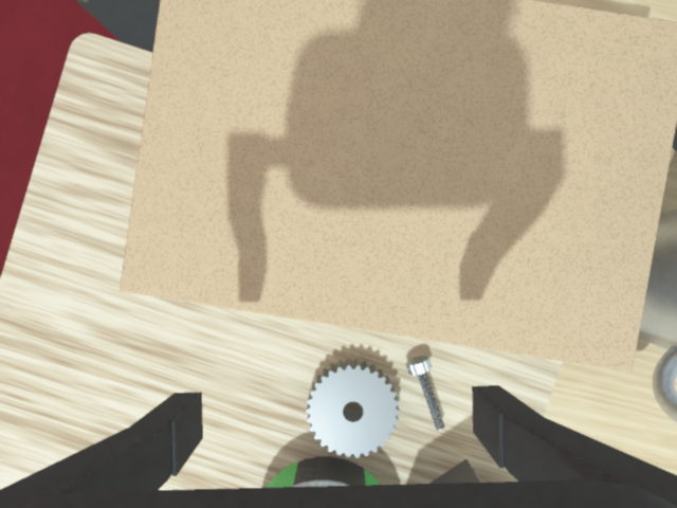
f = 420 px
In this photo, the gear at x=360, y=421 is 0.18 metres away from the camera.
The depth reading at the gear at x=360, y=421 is 0.18 metres.
